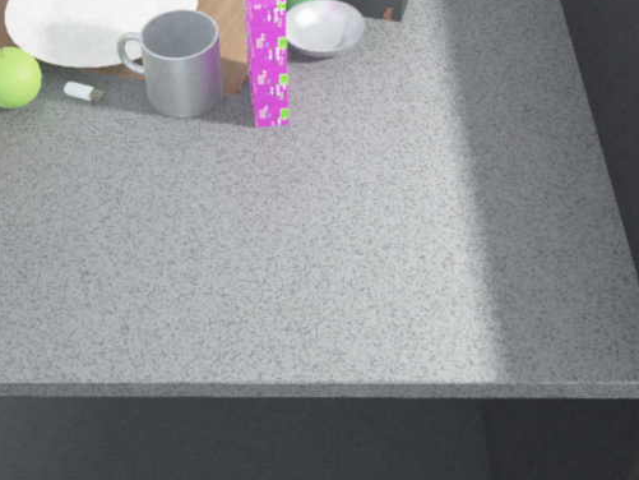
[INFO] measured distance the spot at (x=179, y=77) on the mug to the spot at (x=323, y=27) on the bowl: 23.2 centimeters
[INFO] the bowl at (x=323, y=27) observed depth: 127.8 centimeters
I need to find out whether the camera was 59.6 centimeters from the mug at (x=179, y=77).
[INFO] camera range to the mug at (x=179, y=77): 113.1 centimeters
